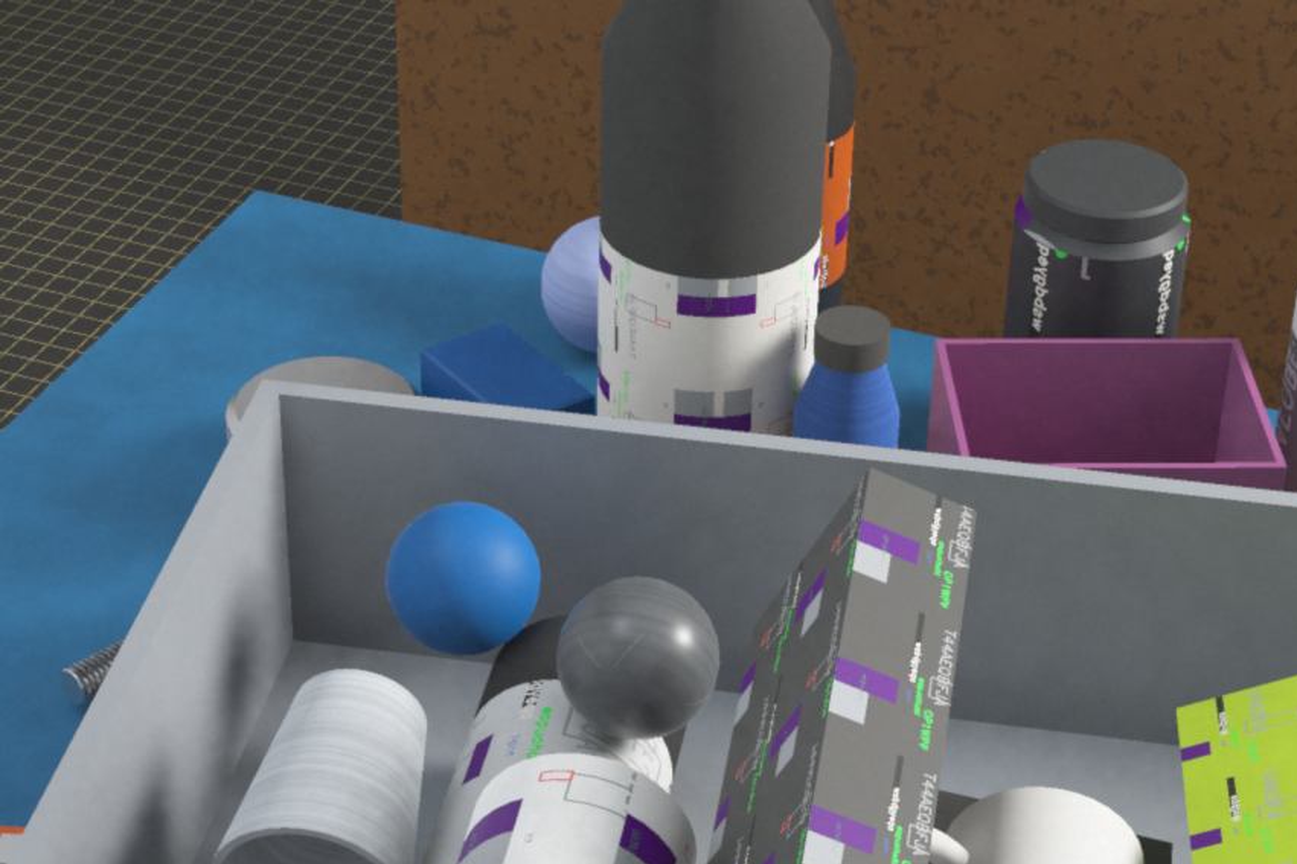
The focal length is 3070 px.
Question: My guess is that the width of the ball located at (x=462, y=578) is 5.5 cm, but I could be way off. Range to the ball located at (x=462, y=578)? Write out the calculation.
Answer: Real size ~ 5.6 cm
Edges: (409, 633), (518, 524)
Size in pixels = sqrt((518 - 409)**2 + (633 - 524)**2) = 154 px
Depth = focal length * real size / size in pixels = 3070 * 5.6 / 154 = 111.6 cm
